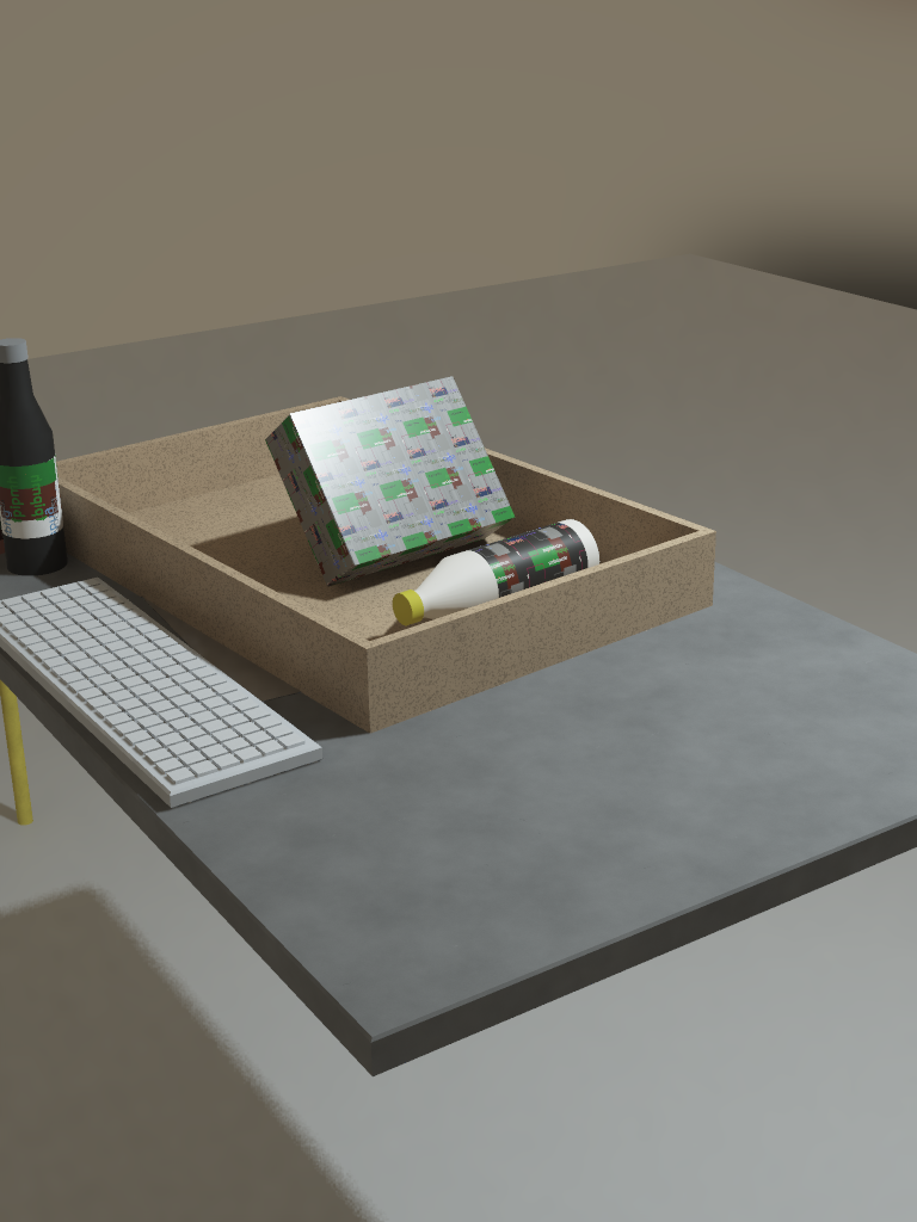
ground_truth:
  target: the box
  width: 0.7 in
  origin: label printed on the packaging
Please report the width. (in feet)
I think there's been a mix-up: it looks like 0.7 feet, not 0.7 in.

